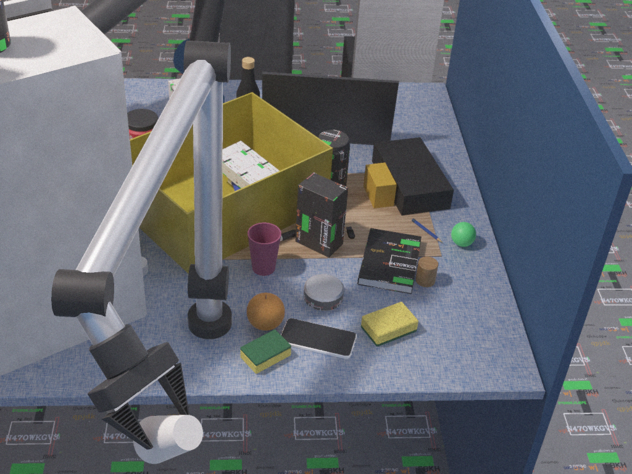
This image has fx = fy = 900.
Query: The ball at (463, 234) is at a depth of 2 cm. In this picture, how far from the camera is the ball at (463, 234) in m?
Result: It looks closer to 2.04 meters, so I'd double-check that 2 cm.
